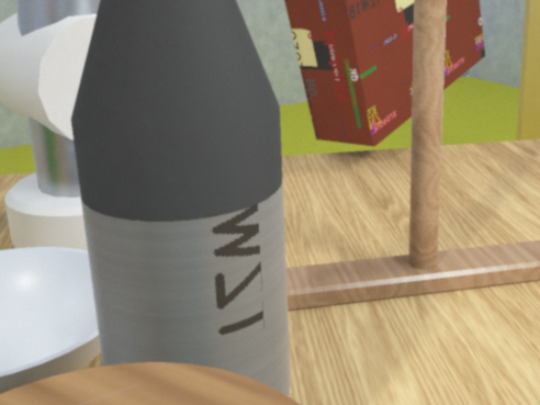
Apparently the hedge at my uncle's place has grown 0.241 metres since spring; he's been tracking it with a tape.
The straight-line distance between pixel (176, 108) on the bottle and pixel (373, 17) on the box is 0.394 metres.
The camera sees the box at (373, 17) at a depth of 0.551 metres.
